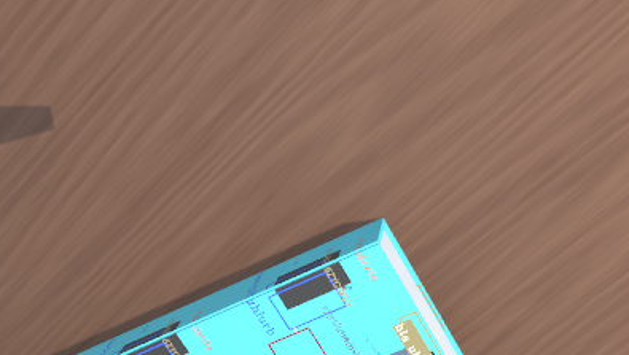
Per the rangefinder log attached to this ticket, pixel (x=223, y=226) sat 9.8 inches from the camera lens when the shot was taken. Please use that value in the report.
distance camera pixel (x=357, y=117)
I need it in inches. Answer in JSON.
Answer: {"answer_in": 8.8}
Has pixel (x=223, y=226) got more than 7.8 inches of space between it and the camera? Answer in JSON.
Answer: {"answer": true}
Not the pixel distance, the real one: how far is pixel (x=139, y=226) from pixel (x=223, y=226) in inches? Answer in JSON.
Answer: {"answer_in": 1.1}
